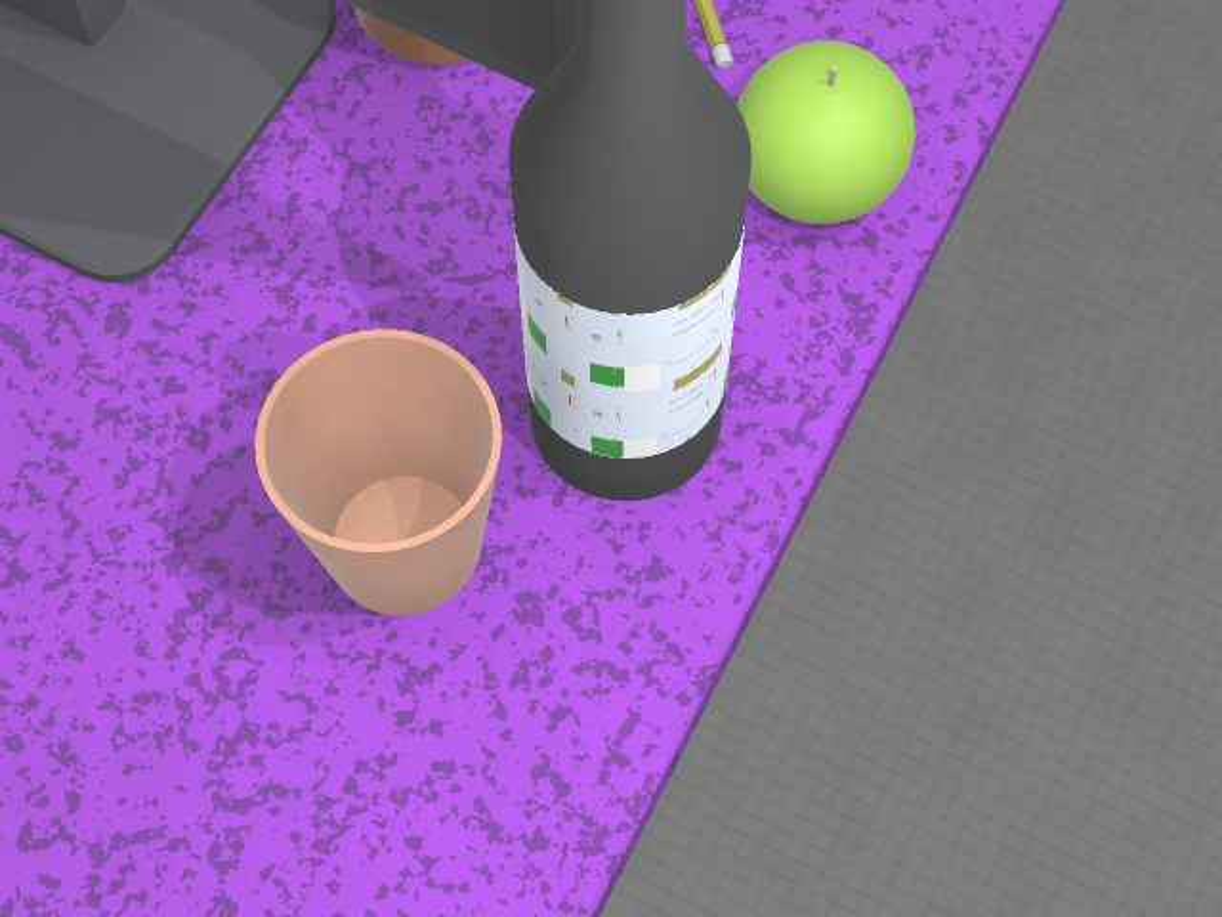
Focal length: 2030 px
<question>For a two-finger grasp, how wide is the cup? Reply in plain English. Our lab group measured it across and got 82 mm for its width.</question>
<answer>82 mm wide.</answer>
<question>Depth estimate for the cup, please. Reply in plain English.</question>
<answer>776 mm.</answer>
